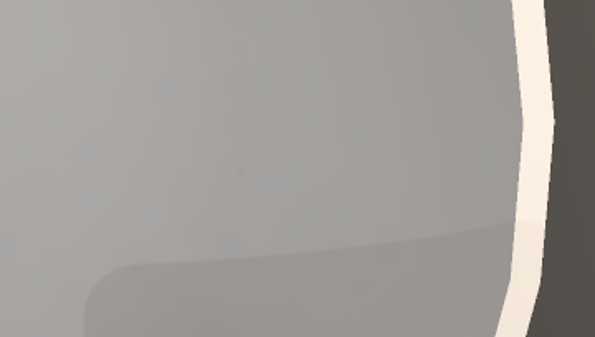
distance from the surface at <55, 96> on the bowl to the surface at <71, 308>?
27mm.
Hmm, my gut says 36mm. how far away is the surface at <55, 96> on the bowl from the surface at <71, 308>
27mm.
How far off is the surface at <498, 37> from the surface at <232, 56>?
38mm.
